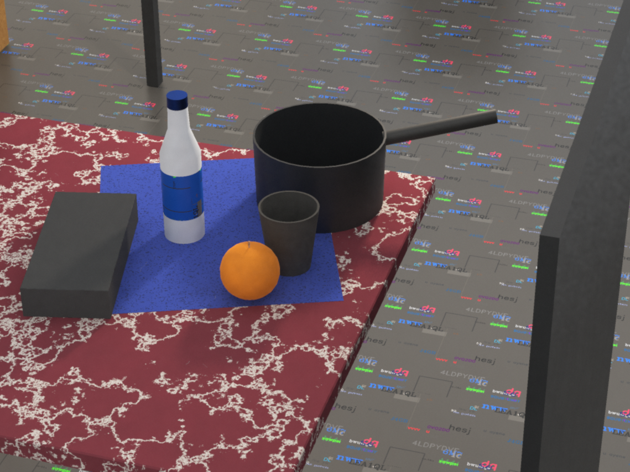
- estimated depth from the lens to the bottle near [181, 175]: 2.34 m
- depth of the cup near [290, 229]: 2.27 m
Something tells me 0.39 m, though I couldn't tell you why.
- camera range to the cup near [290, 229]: 2.27 m
